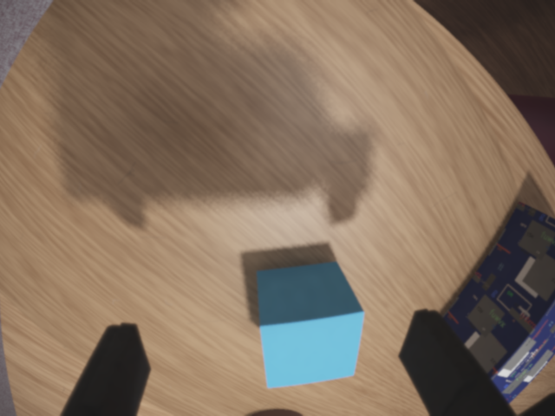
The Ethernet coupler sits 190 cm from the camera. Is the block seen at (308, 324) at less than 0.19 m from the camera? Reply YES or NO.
YES.

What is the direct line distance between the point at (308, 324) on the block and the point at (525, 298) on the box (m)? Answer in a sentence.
In the real scene, the point at (308, 324) on the block and the point at (525, 298) on the box are separated by 0.15 m, point to point.

